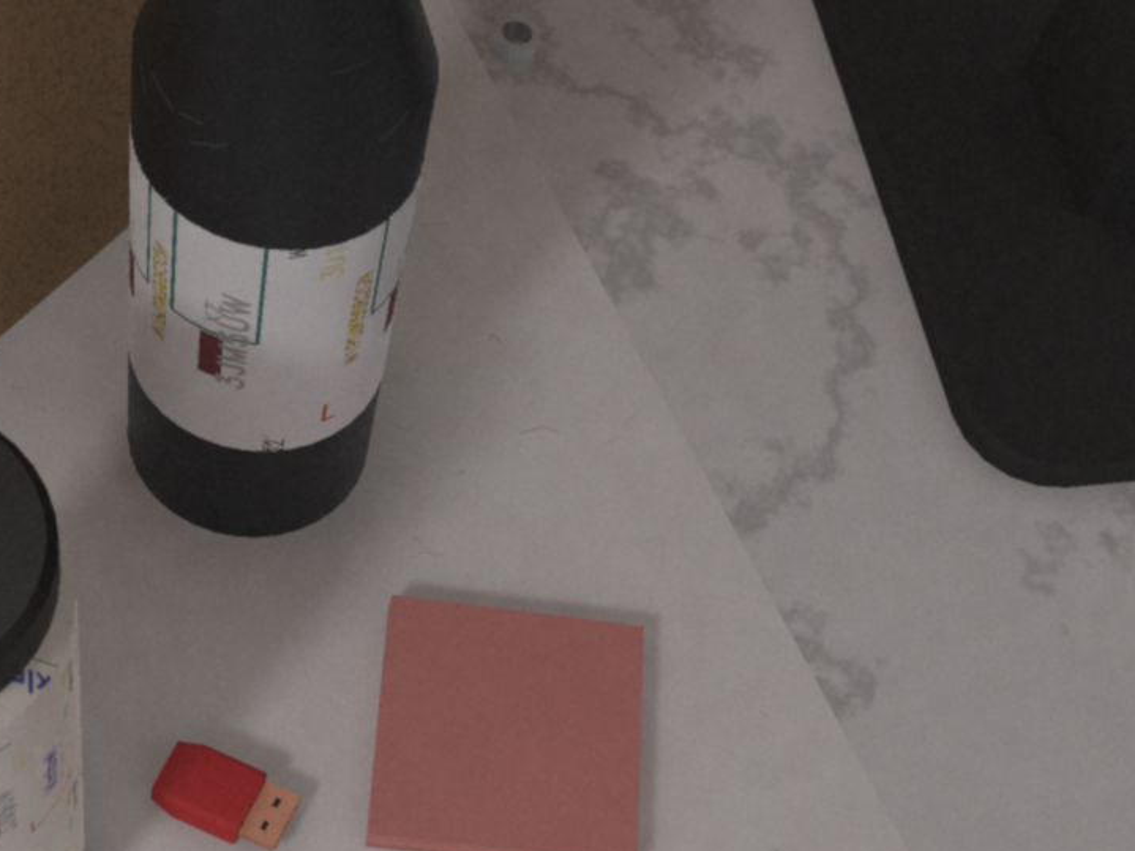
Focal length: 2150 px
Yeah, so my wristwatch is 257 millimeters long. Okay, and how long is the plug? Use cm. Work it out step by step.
Distance from the camera: about 48.3 cm
Edge pixels: (162, 769), (287, 825)
Size in the image = sqrt((287 - 162)^2 + (825 - 769)^2) = 137 px
Physical size = distance from the camera * size in the image / focal length = 48.3 * 137 / 2150 = 3.1 cm
